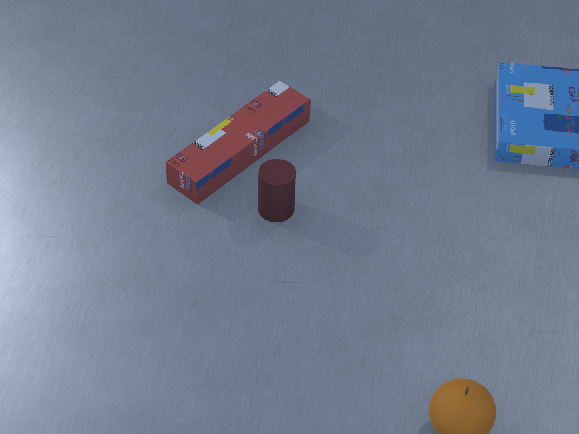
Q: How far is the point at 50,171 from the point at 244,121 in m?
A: Approx. 0.22 m
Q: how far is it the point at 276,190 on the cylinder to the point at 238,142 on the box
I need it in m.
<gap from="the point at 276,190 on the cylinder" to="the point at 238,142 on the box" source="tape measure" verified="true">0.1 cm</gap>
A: That 0.1 cm doesn't fit this picture. I'd estimate 0.1 m.
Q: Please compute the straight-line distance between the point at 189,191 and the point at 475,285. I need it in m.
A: Approx. 0.32 m
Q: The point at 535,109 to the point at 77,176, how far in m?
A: Approx. 0.53 m
